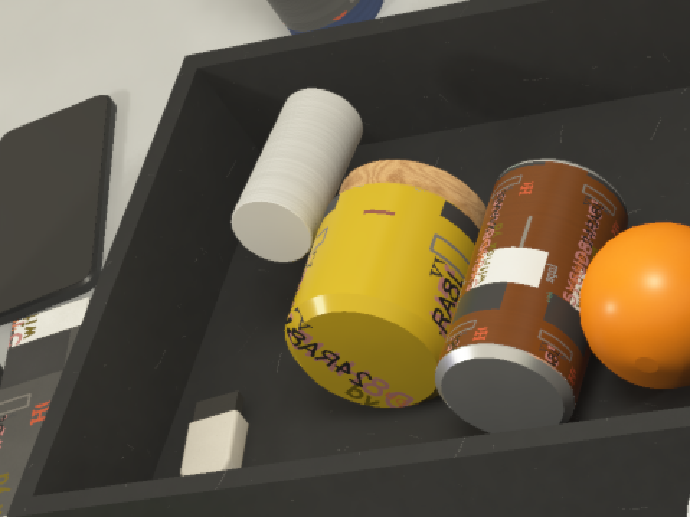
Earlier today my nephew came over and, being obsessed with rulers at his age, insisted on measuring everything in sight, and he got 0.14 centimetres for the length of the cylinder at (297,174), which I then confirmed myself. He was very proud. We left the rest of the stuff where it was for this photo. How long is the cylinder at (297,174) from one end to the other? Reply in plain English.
Roughly 9 centimetres. The 0.14 centimetres figure must have the wrong number or unit.
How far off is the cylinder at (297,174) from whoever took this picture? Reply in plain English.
196 centimetres or so.
